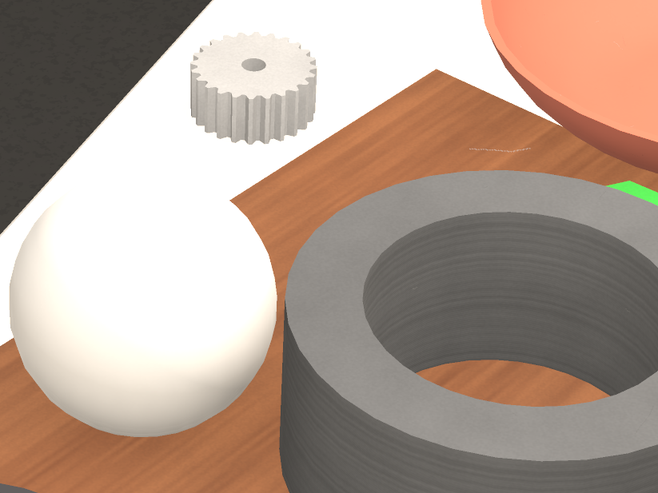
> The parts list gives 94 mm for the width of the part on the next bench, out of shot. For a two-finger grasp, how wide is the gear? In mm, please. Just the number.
38
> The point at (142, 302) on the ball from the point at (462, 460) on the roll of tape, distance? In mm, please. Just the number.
85
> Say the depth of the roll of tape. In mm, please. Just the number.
520
